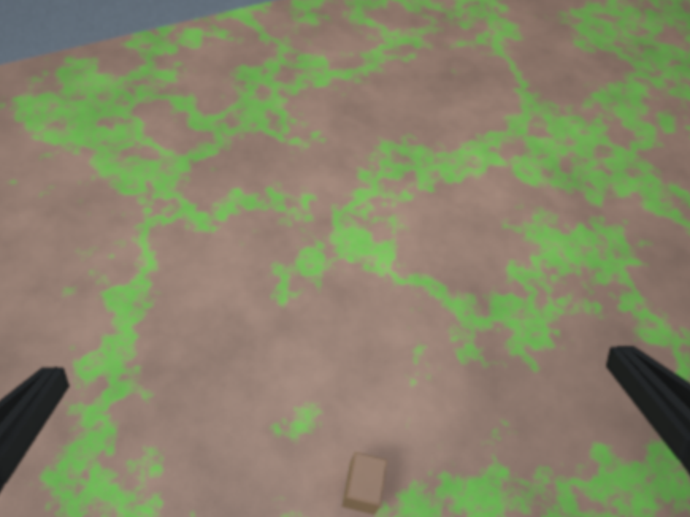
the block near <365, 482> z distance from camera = 29.7 cm
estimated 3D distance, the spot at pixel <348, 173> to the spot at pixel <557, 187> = 18.3 cm
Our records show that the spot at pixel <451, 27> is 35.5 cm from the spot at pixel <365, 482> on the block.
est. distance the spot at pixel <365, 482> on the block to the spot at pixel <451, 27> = 35.5 cm
